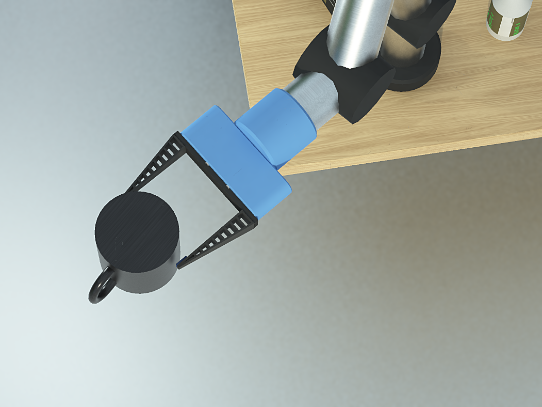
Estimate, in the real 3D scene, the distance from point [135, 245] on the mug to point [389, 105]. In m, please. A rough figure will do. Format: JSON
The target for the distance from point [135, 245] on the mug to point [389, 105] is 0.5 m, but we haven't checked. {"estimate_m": 0.6}
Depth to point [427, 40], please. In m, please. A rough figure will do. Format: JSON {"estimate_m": 2.4}
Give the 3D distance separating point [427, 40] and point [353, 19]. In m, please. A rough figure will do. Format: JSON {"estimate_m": 0.3}
